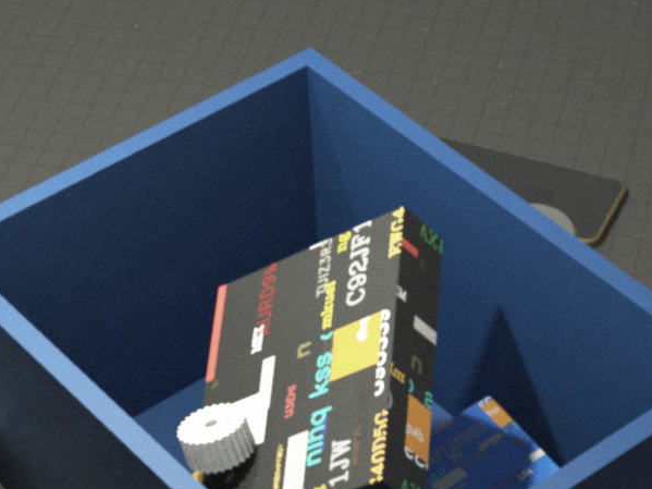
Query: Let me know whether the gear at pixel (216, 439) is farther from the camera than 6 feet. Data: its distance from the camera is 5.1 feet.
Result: No.
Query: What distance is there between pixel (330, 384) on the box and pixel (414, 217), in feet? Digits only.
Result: 0.5
